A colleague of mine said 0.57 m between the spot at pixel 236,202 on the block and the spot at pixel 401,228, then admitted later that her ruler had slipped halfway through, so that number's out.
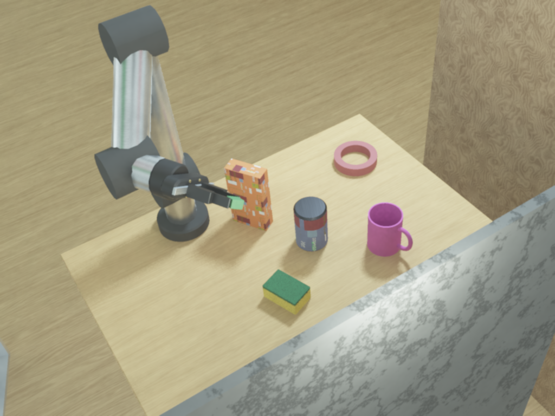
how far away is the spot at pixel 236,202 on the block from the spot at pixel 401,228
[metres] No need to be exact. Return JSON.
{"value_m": 0.43}
